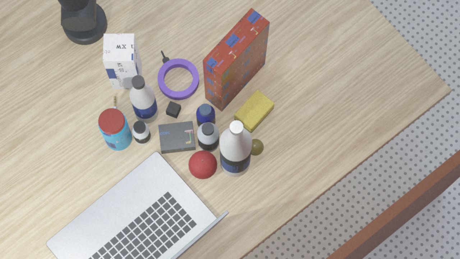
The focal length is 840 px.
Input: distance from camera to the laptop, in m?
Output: 2.08 metres
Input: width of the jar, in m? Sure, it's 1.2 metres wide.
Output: Roughly 0.07 metres. The 1.2 metres figure must have the wrong number or unit.
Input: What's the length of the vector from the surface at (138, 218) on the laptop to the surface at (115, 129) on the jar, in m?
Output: 0.24 metres
